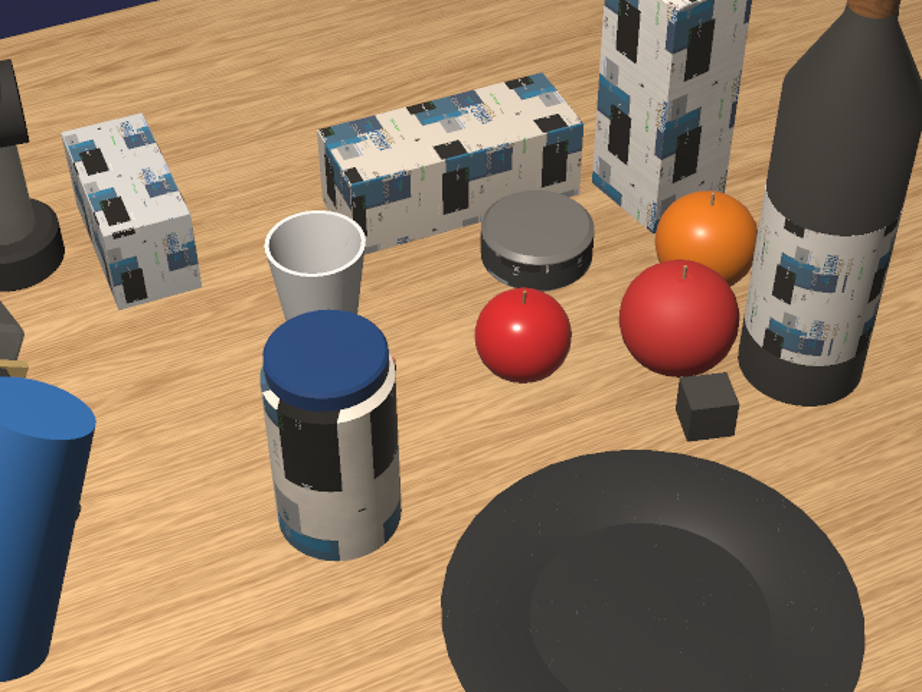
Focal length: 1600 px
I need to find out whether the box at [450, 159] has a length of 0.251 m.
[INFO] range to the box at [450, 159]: 1.197 m
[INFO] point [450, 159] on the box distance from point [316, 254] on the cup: 0.127 m
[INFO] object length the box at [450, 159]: 0.207 m
